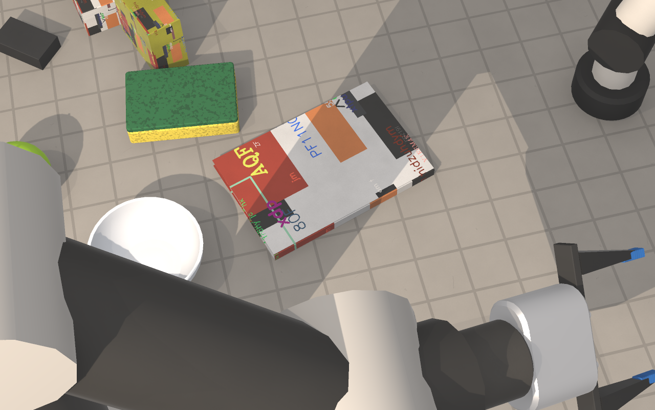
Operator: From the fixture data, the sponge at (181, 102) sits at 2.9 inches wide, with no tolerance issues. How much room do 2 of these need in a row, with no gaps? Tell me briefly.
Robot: It works out to 5.8 inches.
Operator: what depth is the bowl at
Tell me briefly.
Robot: 40.8 inches.
